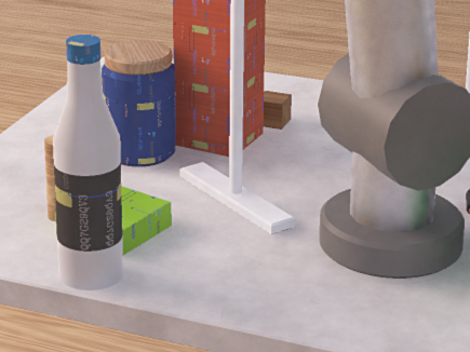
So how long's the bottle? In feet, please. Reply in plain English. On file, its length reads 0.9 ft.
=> The longest visible dimension of the bottle is 0.9 ft.
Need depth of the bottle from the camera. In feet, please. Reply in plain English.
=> The camera sees the bottle at a depth of 4.9 ft.
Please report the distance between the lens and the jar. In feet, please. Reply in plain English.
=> The camera sees the jar at a depth of 5.8 ft.
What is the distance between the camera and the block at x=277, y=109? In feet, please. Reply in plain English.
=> The block at x=277, y=109 has a depth from the camera of 6.3 ft.
